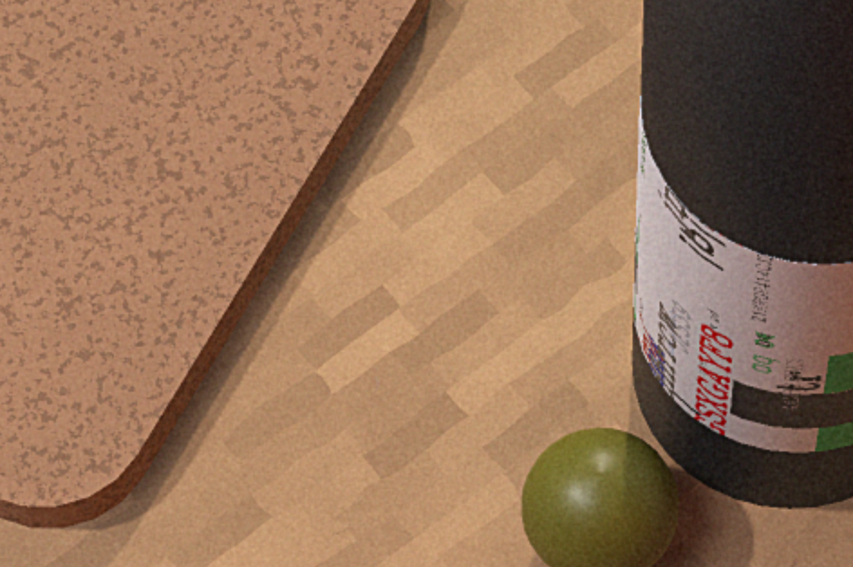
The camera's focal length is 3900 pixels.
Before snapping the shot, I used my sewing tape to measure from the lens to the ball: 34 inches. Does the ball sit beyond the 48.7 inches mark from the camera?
No.

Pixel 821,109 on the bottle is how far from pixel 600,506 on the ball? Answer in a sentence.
I get 6.5 inches.

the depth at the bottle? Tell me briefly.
28.4 inches.

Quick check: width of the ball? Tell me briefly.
1.4 inches

